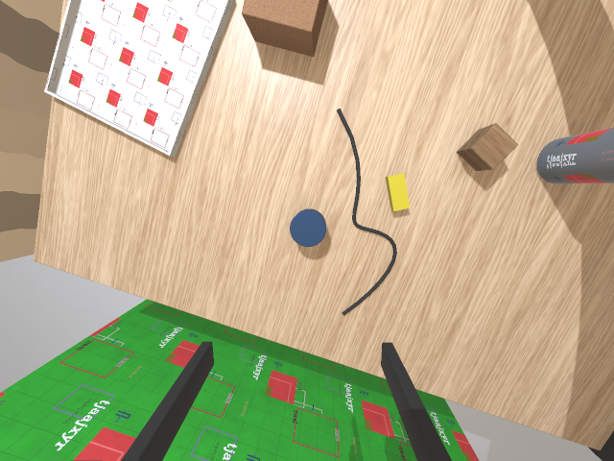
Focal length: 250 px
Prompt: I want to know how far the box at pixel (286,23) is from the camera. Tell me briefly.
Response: It's roughly 319 mm from the lens.

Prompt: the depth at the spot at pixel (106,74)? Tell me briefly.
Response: Depth: 404 mm.

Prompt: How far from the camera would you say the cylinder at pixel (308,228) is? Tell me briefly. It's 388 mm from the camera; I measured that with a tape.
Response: That's 388 mm.

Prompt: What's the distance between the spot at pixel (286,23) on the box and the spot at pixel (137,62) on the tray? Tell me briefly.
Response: It comes to 251 mm.

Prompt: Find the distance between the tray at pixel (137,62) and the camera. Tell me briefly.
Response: The depth is 397 mm.

